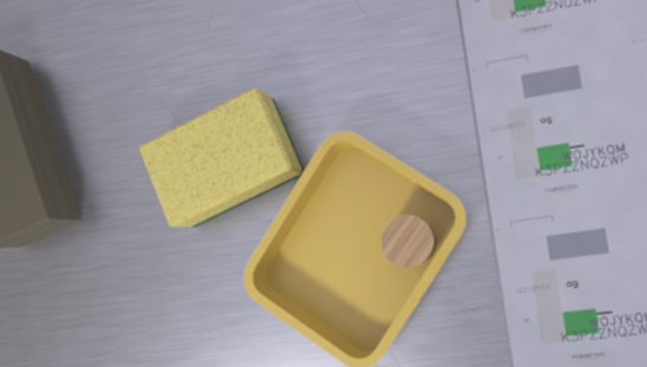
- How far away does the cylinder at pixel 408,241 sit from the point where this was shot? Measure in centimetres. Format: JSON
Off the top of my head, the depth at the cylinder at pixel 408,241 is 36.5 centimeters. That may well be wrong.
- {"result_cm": 30.8}
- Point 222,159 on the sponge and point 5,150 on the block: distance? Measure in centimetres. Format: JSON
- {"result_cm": 15.6}
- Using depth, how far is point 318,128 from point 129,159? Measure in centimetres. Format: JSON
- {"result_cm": 14.1}
